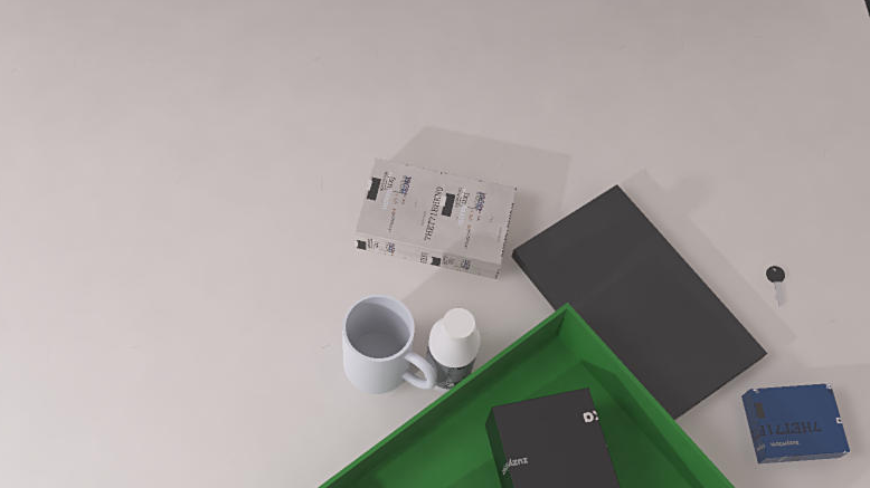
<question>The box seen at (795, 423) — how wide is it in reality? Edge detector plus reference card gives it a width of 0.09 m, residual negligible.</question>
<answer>0.09 m</answer>
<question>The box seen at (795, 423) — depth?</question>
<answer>1.046 m</answer>
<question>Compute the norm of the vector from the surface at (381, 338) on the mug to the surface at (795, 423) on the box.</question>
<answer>0.425 m</answer>
